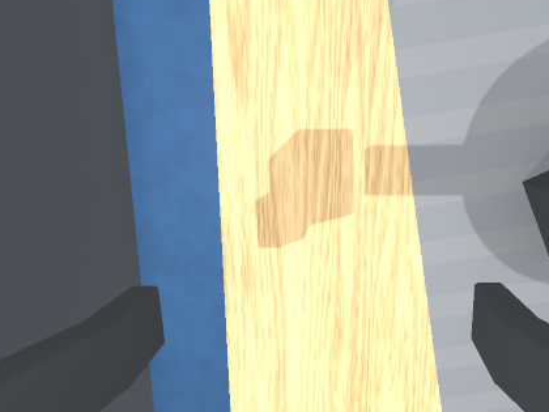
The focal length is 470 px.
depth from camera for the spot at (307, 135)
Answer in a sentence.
I'd estimate 20 centimeters.
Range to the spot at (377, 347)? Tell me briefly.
21 centimeters.
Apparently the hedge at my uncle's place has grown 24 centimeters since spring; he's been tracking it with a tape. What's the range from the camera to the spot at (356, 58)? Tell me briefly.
About 19 centimeters.
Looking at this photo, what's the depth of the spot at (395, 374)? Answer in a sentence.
I'd estimate 22 centimeters.
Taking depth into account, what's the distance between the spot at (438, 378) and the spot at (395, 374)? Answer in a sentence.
My estimate is 2 centimeters.
